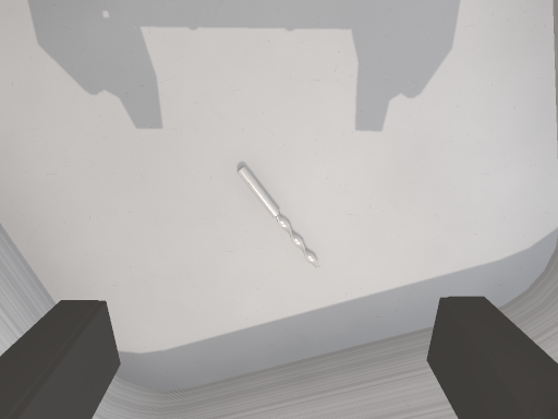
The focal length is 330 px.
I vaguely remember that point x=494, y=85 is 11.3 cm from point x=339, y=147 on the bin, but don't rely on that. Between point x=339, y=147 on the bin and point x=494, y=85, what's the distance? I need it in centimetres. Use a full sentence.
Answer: The segment joining point x=339, y=147 on the bin and point x=494, y=85 has a length of 7.3 cm.
